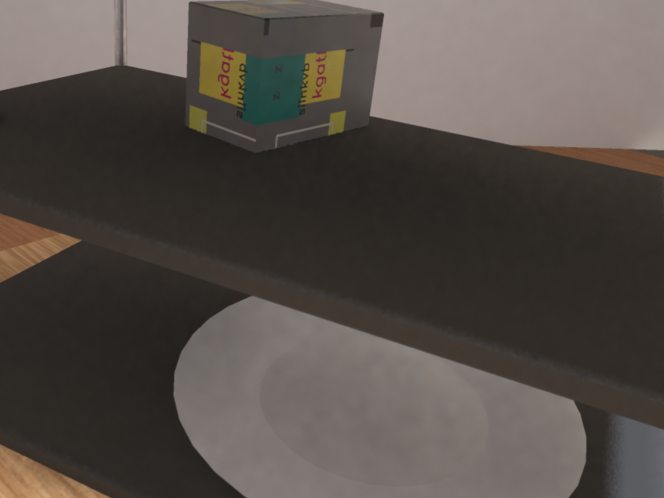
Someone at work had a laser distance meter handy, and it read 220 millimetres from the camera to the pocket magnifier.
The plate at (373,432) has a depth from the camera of 420 millimetres.
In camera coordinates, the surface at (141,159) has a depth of 380 millimetres.
